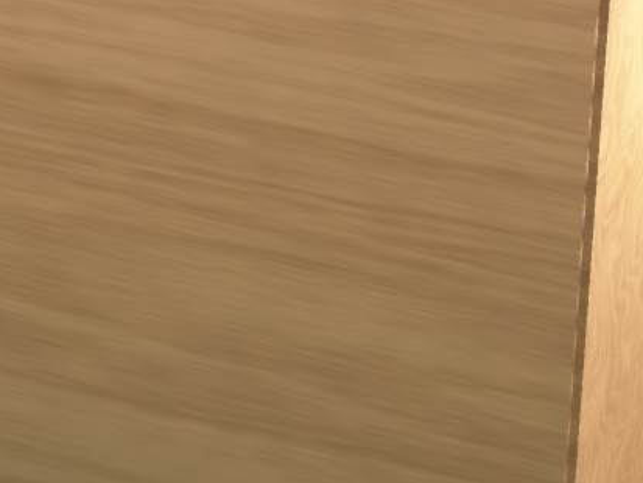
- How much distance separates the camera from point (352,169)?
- 1.63m
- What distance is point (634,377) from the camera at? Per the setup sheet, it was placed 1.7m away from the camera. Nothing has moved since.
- 1.7m
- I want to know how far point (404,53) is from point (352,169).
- 0.06m
